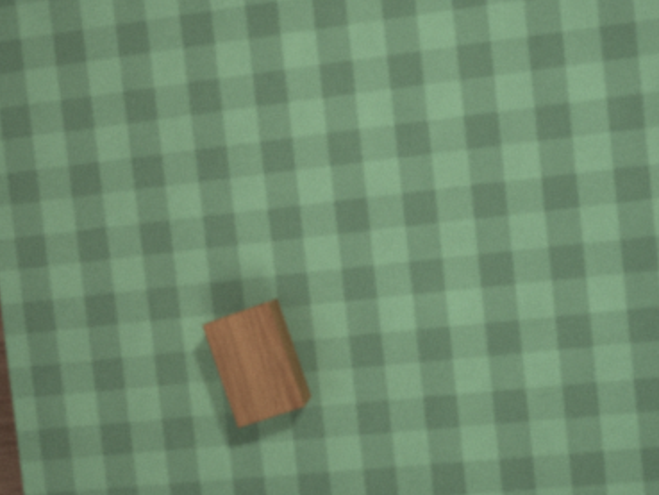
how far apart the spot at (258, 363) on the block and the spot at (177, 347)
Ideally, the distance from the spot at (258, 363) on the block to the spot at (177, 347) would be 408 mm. about 60 mm
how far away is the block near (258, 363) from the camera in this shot about 294 mm
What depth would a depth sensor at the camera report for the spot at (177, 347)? about 324 mm
